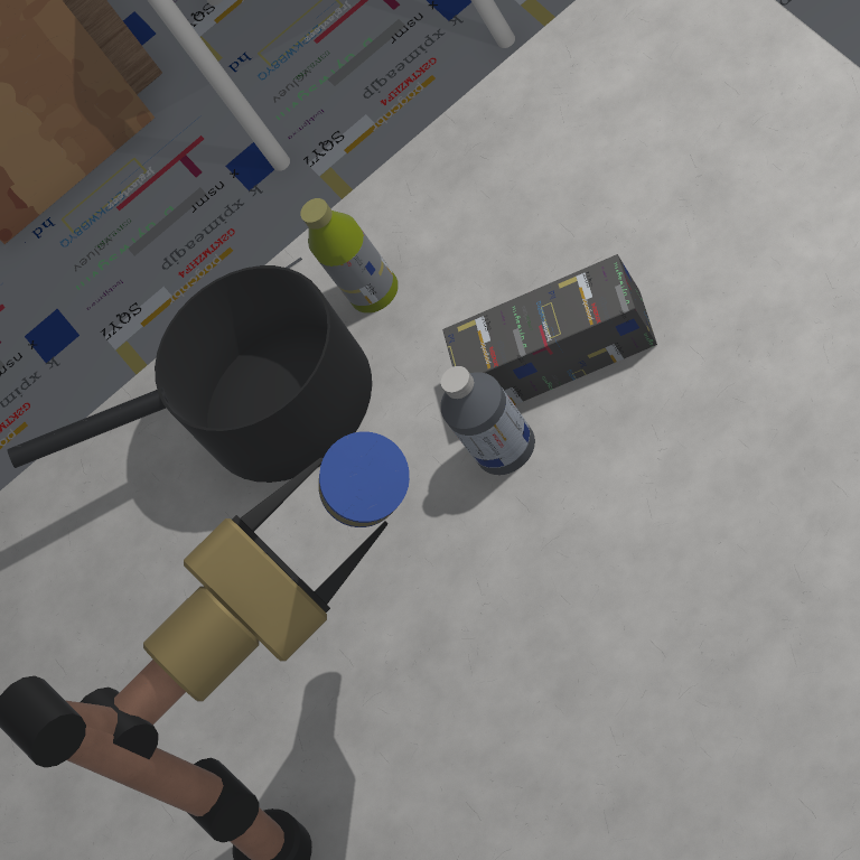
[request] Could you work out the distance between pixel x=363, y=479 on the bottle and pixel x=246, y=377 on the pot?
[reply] 0.69 meters.
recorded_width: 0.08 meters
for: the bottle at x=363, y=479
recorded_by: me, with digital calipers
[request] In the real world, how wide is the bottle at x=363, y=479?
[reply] 0.08 meters.
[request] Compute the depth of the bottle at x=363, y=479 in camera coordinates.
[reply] 2.4 meters.
